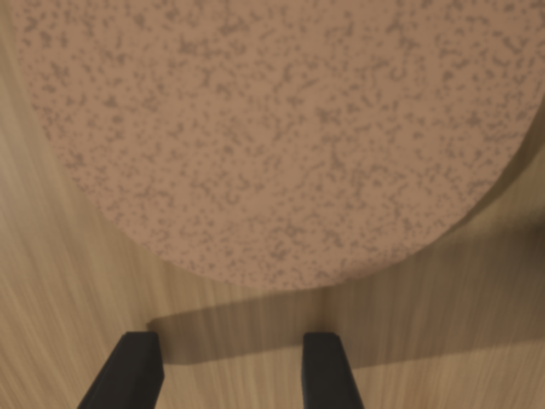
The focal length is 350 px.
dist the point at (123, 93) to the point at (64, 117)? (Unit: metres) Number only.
0.013
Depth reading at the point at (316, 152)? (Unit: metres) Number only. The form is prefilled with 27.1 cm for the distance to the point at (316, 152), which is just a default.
0.07
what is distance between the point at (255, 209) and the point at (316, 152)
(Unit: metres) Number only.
0.018
